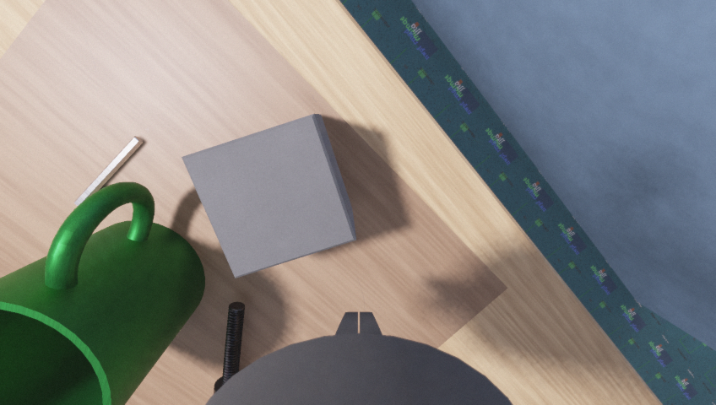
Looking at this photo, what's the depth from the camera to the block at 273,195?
0.151 m.

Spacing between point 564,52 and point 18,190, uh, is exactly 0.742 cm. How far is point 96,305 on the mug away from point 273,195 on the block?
0.08 m.

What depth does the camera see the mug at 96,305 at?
0.137 m.

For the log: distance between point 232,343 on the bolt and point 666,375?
1.815 m.

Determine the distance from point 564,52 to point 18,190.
That 0.742 cm doesn't fit this picture. I'd estimate 0.742 m.

